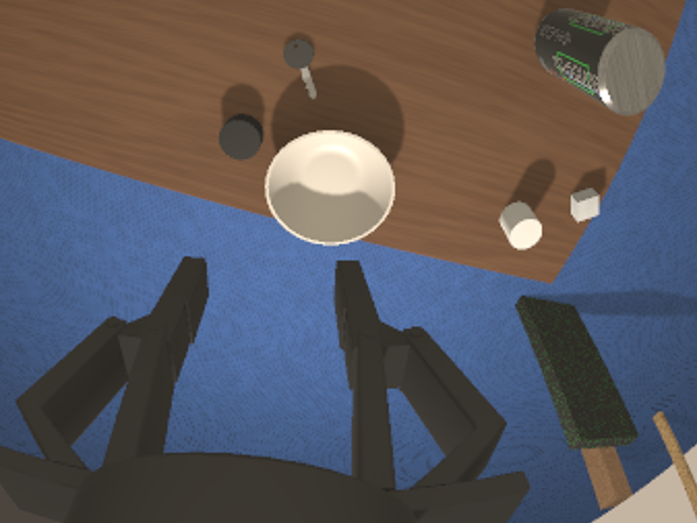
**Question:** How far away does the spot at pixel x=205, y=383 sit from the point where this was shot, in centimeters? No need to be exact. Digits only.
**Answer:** 216

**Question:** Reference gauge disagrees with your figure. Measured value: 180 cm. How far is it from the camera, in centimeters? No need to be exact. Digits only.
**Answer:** 180

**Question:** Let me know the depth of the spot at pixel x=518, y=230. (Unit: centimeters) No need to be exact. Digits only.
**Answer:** 36

